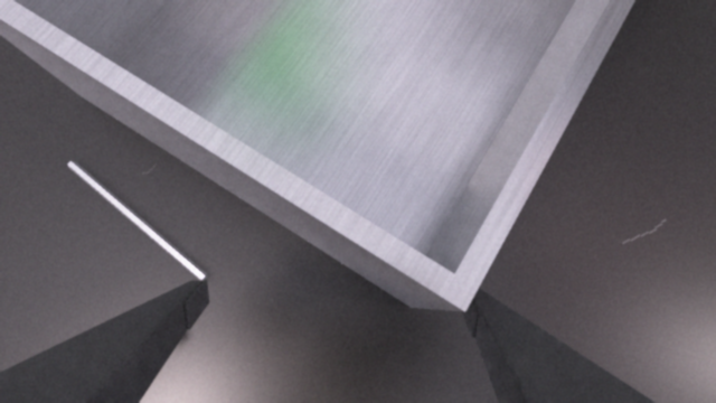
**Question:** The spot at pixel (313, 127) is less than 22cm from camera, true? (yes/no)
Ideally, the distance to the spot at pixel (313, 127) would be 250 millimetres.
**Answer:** Yes

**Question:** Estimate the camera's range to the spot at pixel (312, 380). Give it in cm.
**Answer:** 16cm

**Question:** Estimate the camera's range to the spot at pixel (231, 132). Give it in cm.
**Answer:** 18.1cm

